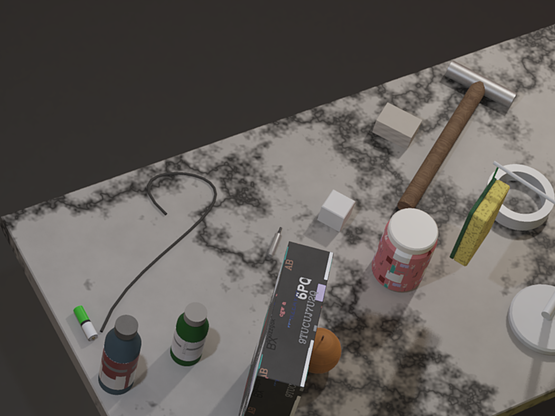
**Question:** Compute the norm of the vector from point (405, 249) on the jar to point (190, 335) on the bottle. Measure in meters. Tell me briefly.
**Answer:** Going straight from point (405, 249) on the jar to point (190, 335) on the bottle covers 0.33 meters.

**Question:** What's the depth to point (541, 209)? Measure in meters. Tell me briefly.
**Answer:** Measured from the camera, point (541, 209) is 2.84 meters away.

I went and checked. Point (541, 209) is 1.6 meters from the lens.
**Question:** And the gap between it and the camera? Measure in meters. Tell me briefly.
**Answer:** In camera coordinates, point (541, 209) has a depth of 1.6 meters.

